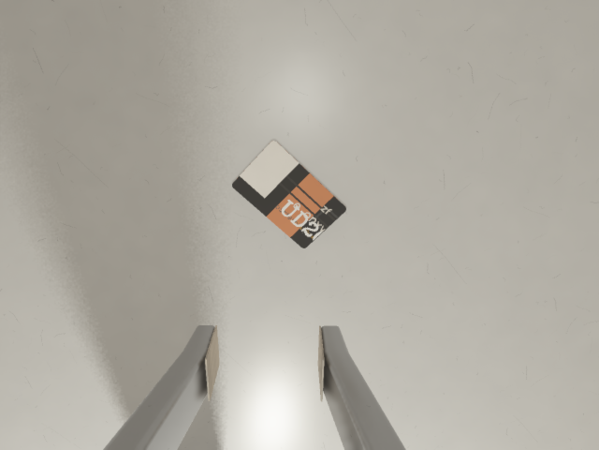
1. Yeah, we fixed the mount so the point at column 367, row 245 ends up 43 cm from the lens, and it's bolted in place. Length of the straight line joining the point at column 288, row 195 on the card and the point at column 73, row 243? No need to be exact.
24 cm
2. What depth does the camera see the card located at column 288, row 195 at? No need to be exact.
41 cm
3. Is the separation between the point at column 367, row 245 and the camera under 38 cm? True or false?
false
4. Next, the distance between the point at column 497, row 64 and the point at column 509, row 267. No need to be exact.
21 cm
